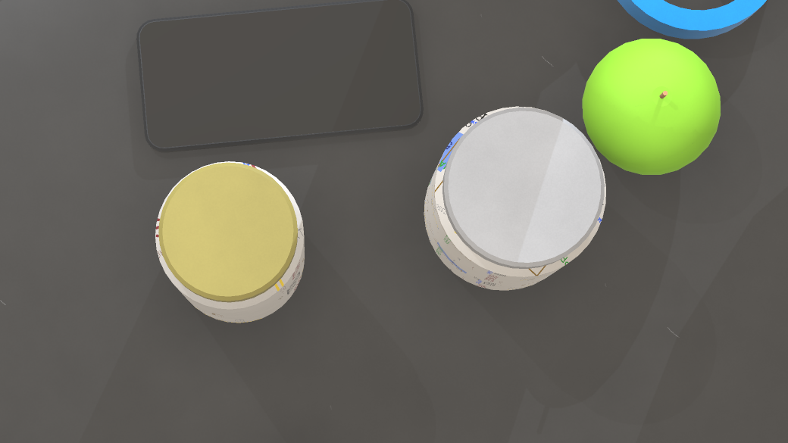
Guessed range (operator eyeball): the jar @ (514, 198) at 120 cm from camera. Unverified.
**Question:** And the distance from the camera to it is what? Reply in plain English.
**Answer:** I'd say 100 cm.

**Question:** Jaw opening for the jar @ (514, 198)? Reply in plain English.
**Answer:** Roughly 8.5 cm.

